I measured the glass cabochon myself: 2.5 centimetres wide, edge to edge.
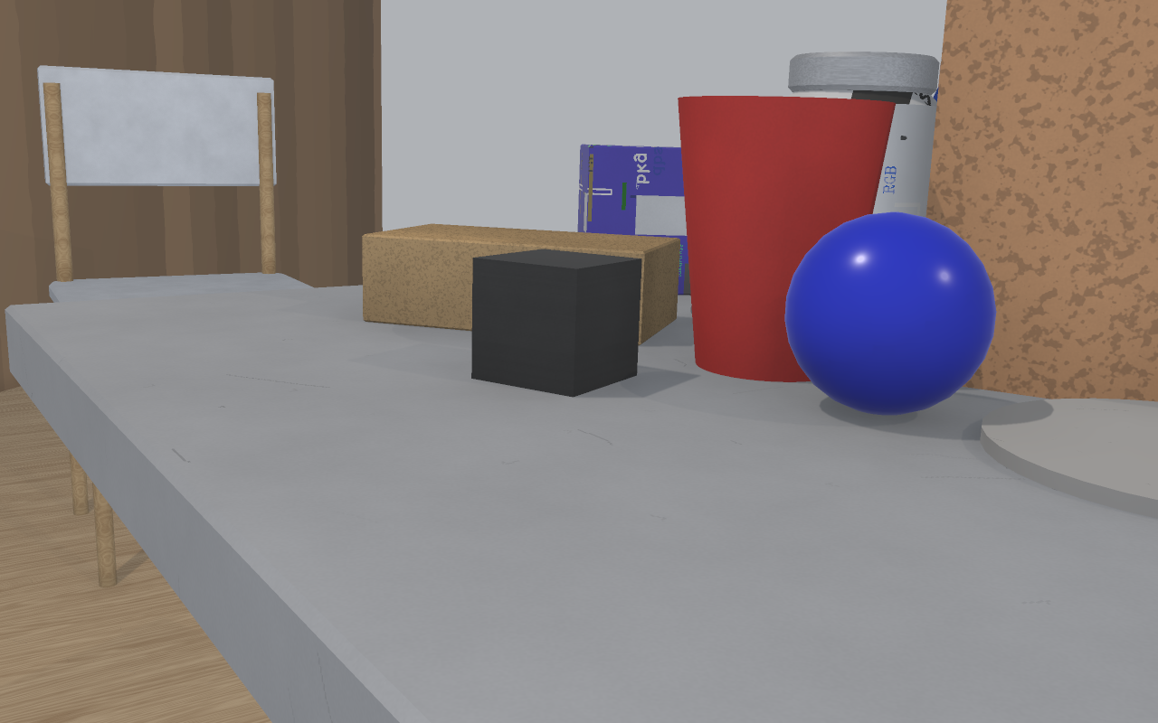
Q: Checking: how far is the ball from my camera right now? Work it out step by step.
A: Actual span ≈ 5.4 cm
Edge pixels: (796, 360), (983, 266)
Span in pixels = √((983 − 796)² + (360 − 266)²) = 209 px
Focal length ≈ 1060 px
Depth = focal length × actual span / span in pixels = 1060 × 5.4 / 209 = 27.4 cm
